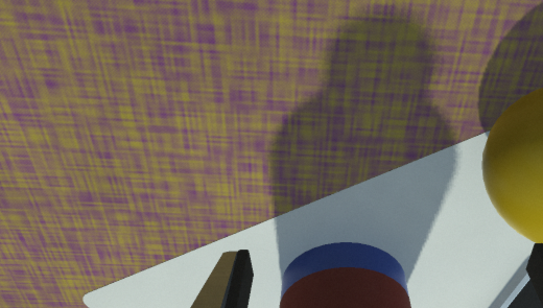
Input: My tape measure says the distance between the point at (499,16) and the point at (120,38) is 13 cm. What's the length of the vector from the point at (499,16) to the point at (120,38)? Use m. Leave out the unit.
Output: 0.13
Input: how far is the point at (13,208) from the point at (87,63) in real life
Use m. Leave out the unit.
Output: 0.088
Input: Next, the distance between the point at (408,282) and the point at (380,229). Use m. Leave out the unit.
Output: 0.043
